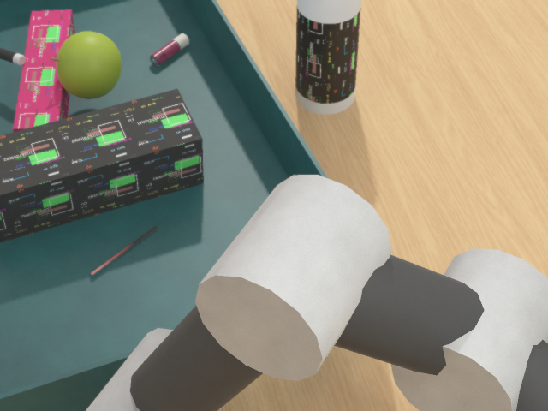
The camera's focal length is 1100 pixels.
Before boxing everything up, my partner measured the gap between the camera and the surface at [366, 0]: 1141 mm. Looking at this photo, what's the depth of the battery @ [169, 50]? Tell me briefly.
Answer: Along the camera's viewing axis, the battery @ [169, 50] is 1064 mm out.
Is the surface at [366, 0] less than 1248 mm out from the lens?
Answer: Yes.
